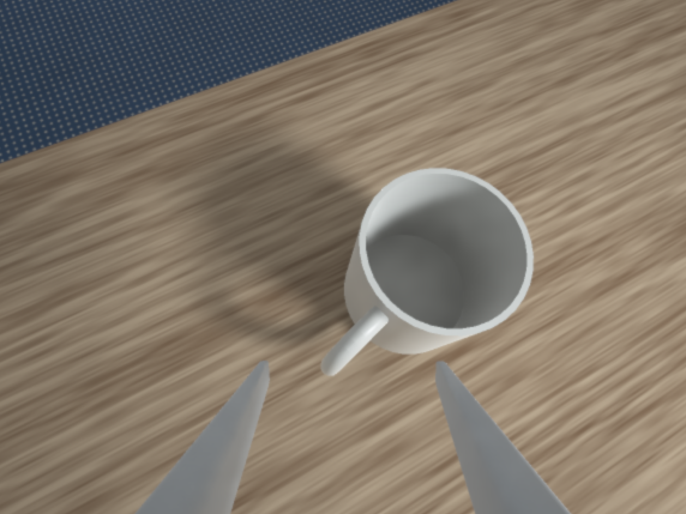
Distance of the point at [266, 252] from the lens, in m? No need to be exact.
Depth: 0.28 m.

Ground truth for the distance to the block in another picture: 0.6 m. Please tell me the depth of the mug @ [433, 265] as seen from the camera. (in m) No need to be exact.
0.28 m from the camera.

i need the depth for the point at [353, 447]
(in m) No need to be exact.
About 0.25 m from the camera.

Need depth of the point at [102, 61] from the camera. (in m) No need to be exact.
1.05 m from the camera.

